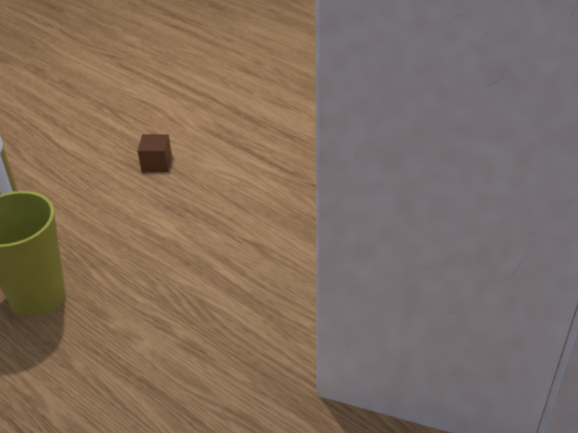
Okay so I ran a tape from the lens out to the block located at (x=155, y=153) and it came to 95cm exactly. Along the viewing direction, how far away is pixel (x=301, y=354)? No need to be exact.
Approximately 75cm.
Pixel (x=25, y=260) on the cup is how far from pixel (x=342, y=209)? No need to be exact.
Approximately 33cm.
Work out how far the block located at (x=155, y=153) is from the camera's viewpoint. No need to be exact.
95cm.
